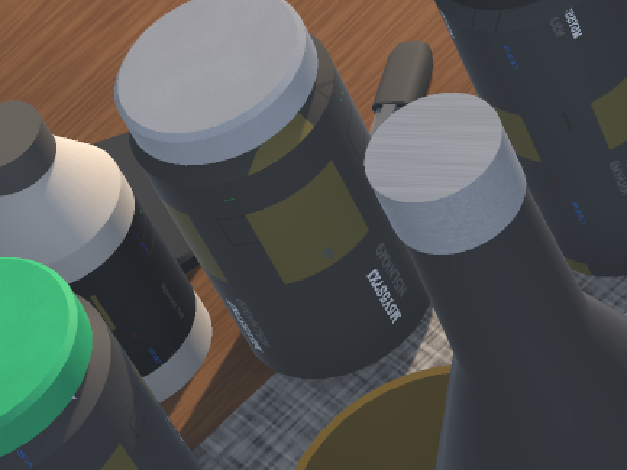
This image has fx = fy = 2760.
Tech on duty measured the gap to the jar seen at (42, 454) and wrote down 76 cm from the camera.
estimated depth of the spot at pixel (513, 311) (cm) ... 53.6
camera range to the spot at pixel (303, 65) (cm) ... 79.1
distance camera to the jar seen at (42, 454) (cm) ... 76
